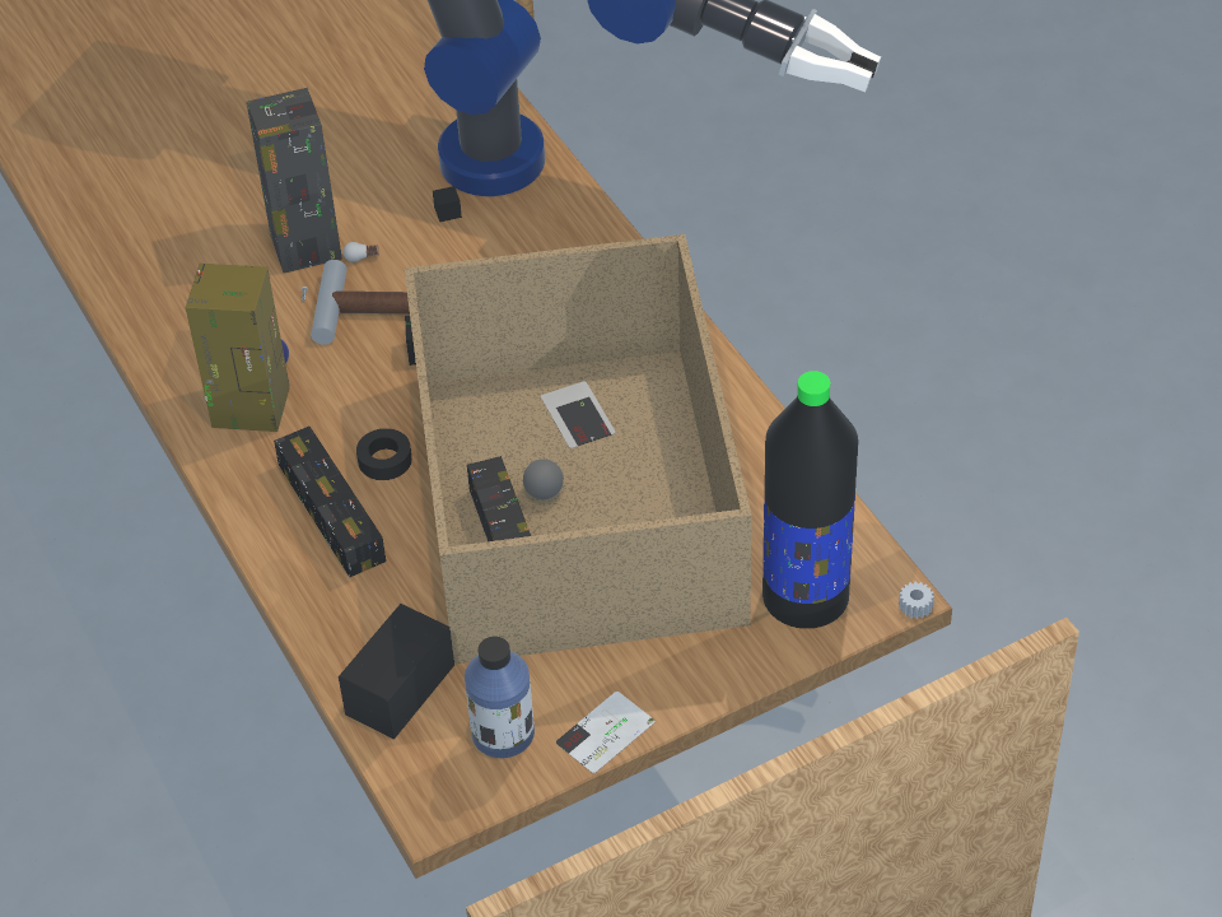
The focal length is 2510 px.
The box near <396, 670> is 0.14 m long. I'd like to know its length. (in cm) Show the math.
True size = 14.0 cm (your figure)
There's nothing to calculate: the length is 14.0 cm.
